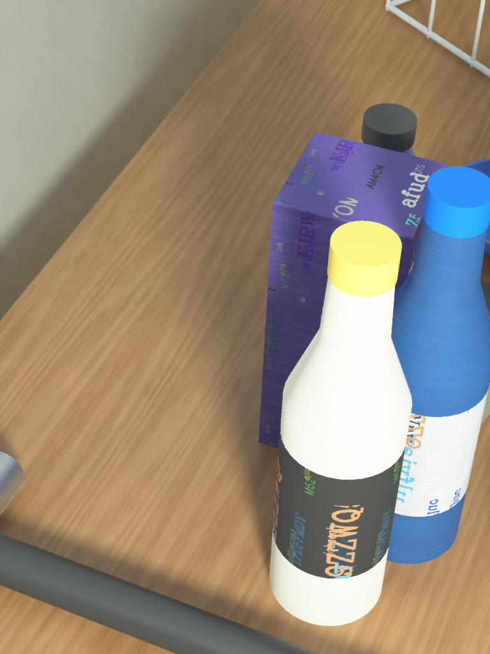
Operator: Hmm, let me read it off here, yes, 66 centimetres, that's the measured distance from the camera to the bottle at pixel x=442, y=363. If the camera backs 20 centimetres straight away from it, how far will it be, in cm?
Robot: 86
